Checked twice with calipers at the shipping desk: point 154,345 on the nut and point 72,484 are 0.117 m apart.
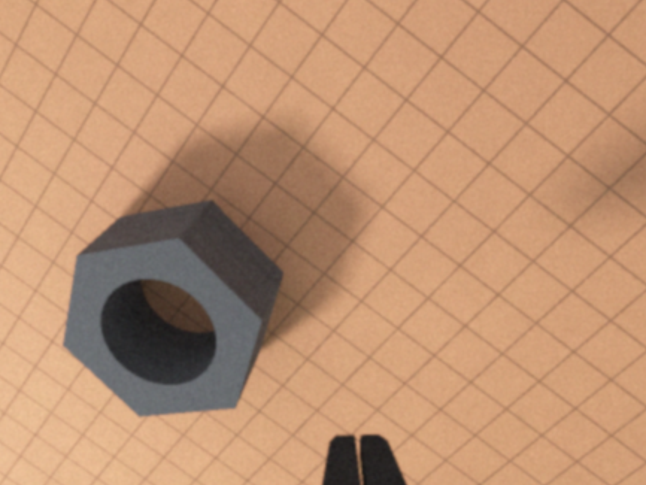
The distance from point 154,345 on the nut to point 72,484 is 0.117 m.
